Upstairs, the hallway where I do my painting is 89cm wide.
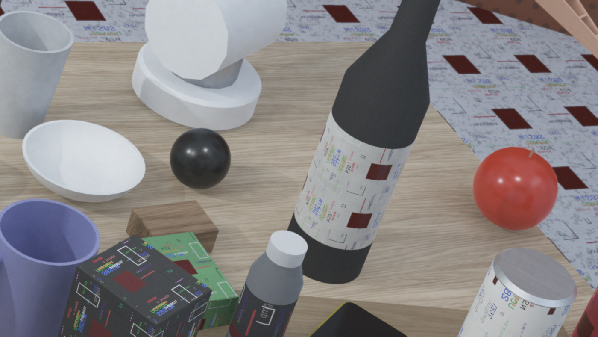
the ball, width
5.6cm.
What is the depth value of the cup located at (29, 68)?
128.4cm.
